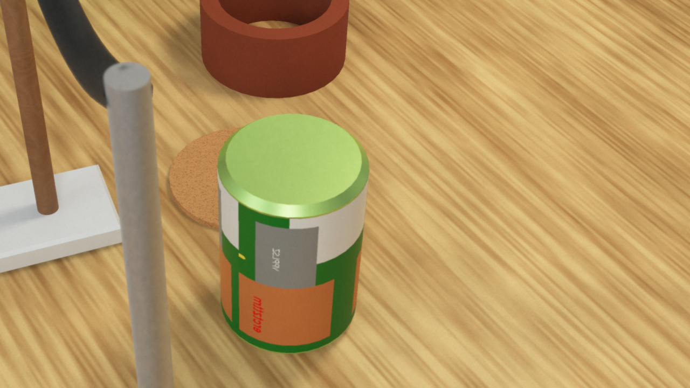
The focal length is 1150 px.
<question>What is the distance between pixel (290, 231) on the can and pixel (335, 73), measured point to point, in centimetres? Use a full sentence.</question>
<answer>The direct distance between pixel (290, 231) on the can and pixel (335, 73) works out to 25.8 centimetres.</answer>
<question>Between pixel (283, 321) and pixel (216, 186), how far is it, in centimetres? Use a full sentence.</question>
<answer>The segment joining pixel (216, 186) and pixel (283, 321) has a length of 13.5 centimetres.</answer>
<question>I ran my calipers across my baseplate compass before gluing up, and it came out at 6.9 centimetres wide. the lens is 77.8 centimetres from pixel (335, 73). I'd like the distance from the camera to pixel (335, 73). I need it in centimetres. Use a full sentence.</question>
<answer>Pixel (335, 73) has a depth from the camera of 77.8 centimetres.</answer>
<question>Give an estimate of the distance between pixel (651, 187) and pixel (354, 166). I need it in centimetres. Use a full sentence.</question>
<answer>The segment joining pixel (651, 187) and pixel (354, 166) has a length of 25 centimetres.</answer>
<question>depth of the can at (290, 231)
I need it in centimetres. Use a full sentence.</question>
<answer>Along the camera's viewing axis, the can at (290, 231) is 54 centimetres out.</answer>
